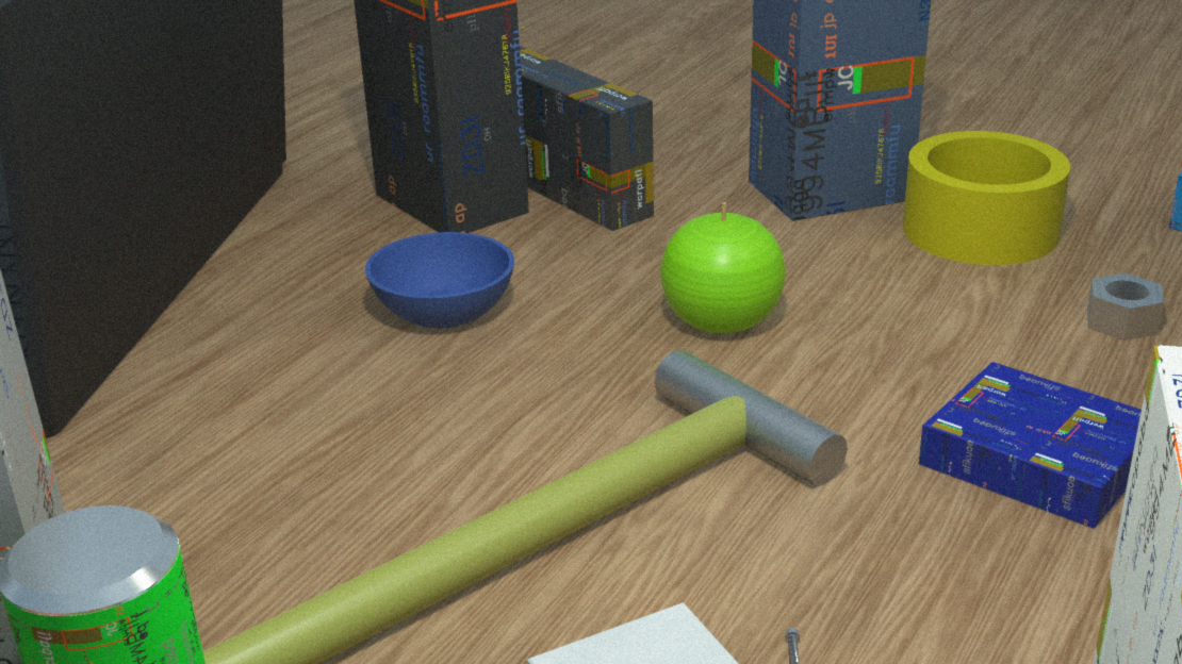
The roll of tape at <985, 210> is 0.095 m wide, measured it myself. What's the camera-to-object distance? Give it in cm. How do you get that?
Physical size = 9.5 cm (your figure)
Opposite edges: (906, 191), (1063, 204)
Size in pixels = sqrt((1063 - 906)**2 + (204 - 191)**2) = 158 px
Focal length ~ 1520 px
Depth = focal length * physical size / size in pixels = 1520 * 9.5 / 158 = 91.4 cm
